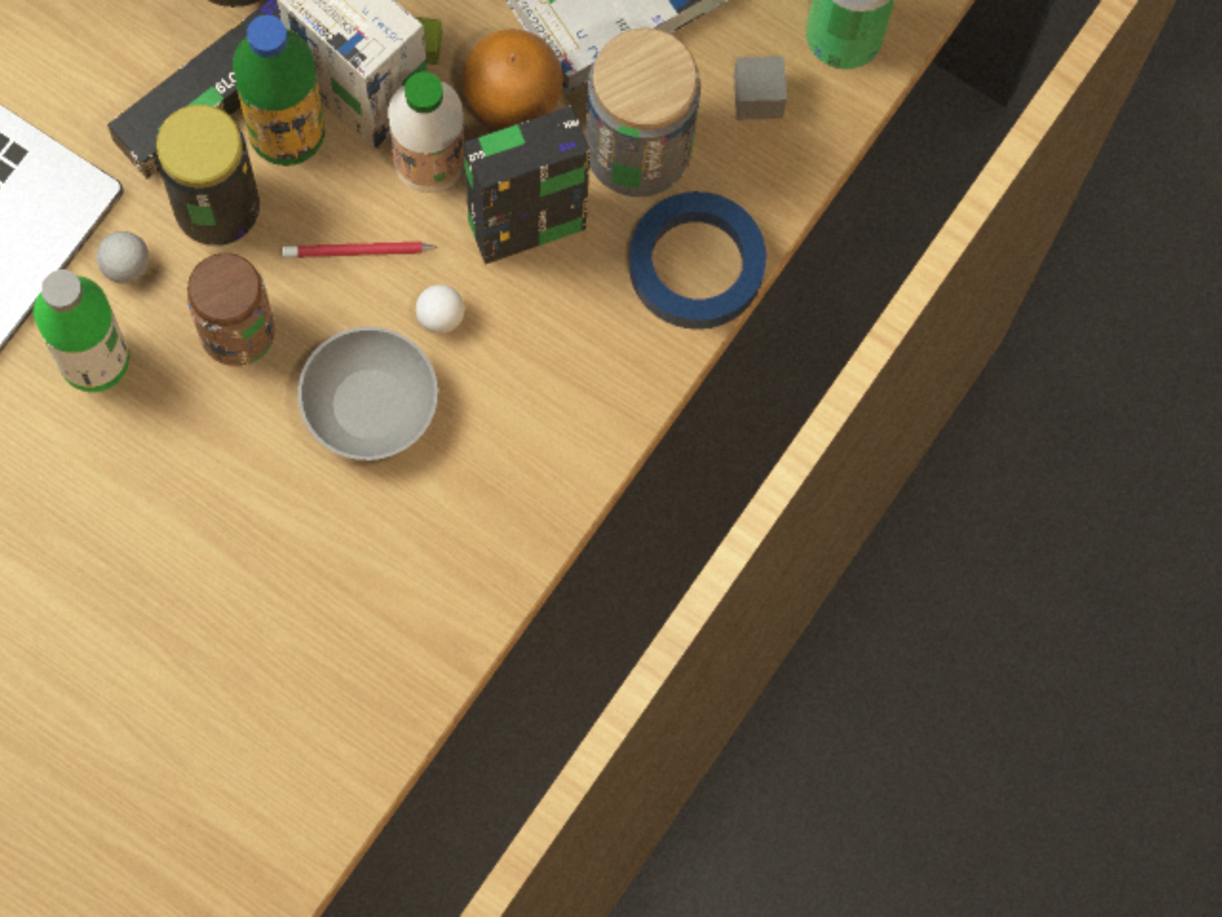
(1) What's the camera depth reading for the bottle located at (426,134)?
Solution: approx. 2.23 m
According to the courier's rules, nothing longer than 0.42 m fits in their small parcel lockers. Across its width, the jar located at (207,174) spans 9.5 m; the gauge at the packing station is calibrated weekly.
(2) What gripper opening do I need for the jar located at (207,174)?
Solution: About 0.07 m, going by the photo. Is 9.5 m a typo?
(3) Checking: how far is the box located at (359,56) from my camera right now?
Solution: approx. 2.21 m
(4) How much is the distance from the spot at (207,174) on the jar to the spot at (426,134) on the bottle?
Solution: approx. 0.18 m
